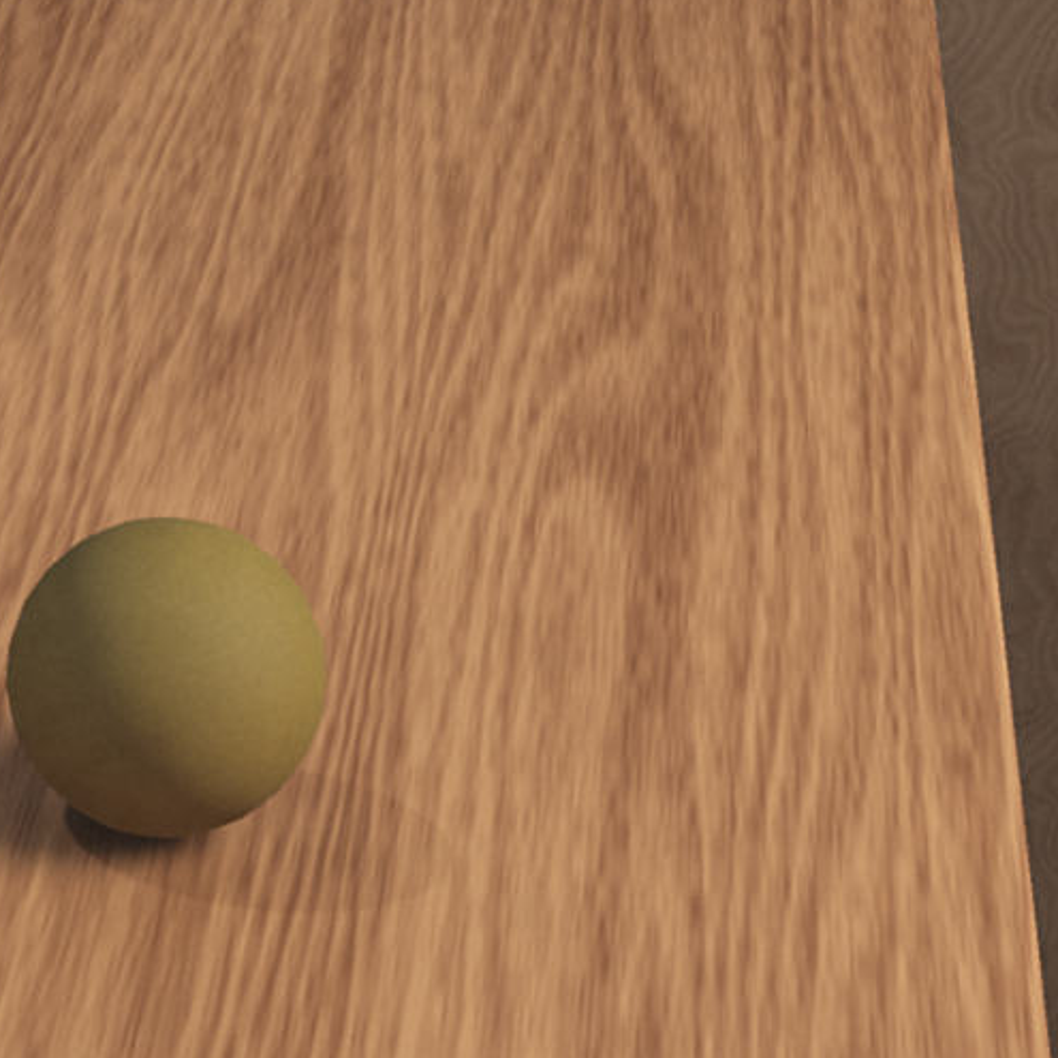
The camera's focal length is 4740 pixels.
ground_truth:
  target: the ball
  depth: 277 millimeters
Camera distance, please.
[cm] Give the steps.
Depth = 27.7 cm, as given
There's nothing to calculate: the depth is 27.7 cm.
